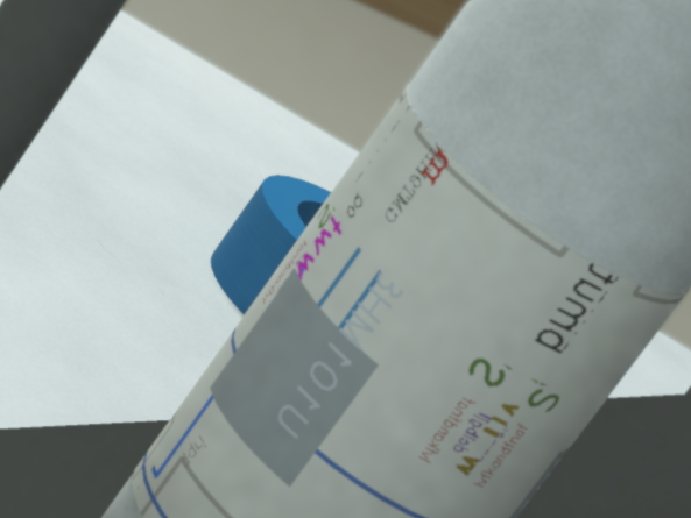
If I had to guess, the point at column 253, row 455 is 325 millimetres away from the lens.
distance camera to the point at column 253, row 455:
452 millimetres
